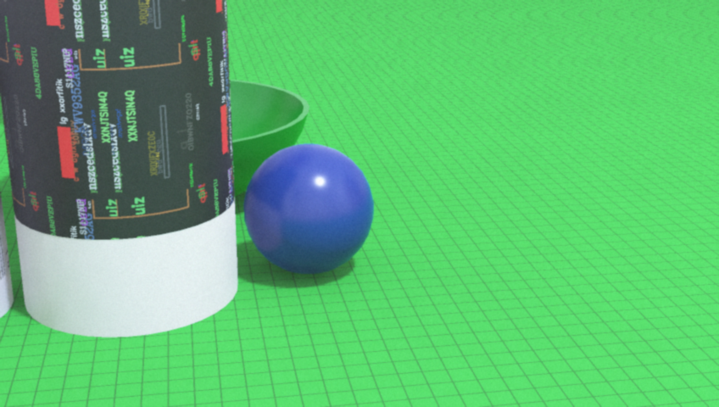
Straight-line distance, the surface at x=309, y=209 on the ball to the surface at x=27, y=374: 13 centimetres.
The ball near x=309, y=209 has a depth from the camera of 41 centimetres.
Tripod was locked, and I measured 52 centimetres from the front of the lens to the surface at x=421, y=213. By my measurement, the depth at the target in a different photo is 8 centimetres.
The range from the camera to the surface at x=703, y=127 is 68 centimetres.
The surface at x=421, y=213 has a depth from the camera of 52 centimetres.
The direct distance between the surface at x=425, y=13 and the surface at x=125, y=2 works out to 84 centimetres.
